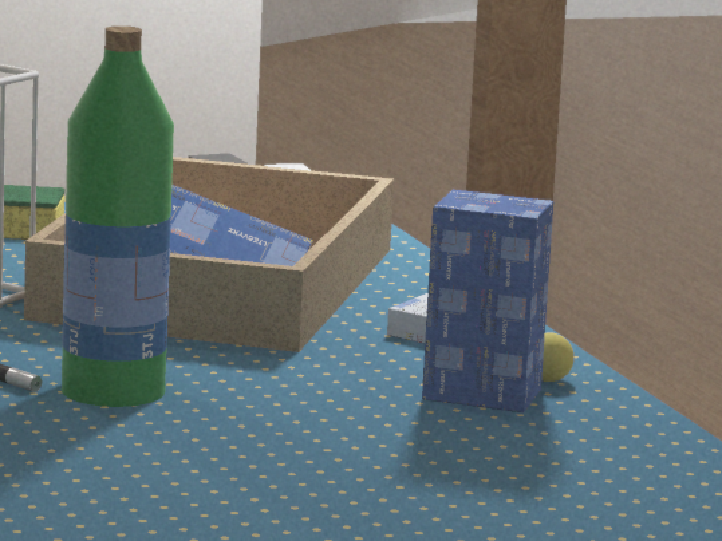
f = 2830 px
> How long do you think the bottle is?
Approx. 0.32 m
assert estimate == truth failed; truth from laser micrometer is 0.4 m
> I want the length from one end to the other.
0.4 m
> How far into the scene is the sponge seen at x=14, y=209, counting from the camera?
Approx. 3.61 m
